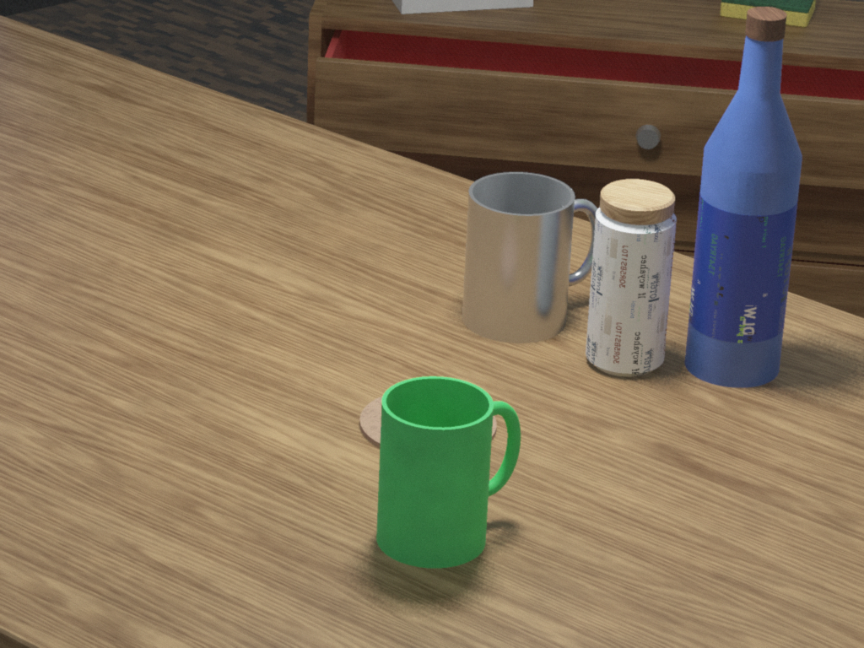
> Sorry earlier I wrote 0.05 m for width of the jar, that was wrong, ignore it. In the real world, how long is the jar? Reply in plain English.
Somewhere around 0.16 m.
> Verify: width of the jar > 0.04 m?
yep
